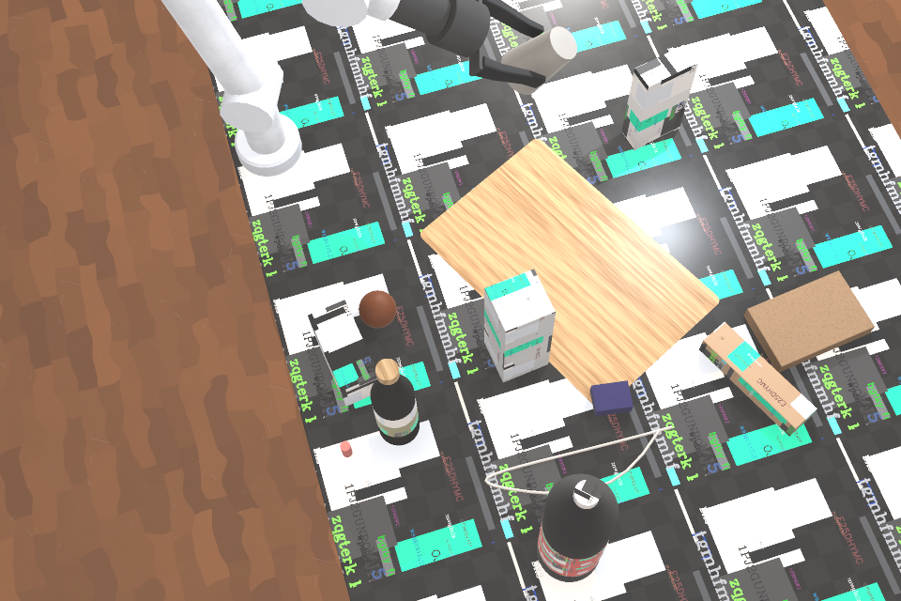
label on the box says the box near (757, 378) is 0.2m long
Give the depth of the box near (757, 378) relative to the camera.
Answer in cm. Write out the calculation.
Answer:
Real size ~ 20.0 cm (from the question)
Endpoints: (710, 333), (803, 423)
Size in pixels = sqrt((803 - 710)**2 + (423 - 333)**2) = 129 px
Focal length ~ 1130 px
Distance = focal length * real size / size in pixels = 1130 * 20.0 / 129 = 175.2 cm
